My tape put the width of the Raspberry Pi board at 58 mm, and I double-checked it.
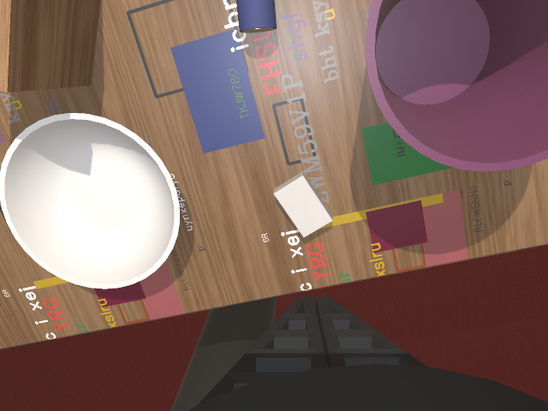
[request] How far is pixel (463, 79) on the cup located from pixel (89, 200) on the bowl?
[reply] 216 mm
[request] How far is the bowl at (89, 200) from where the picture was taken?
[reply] 241 mm
